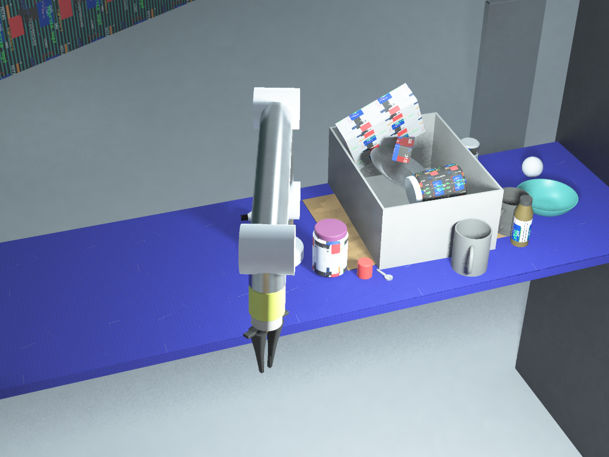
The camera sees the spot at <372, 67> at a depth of 5.26 m.
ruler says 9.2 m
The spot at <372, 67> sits 9.2 m from the camera.
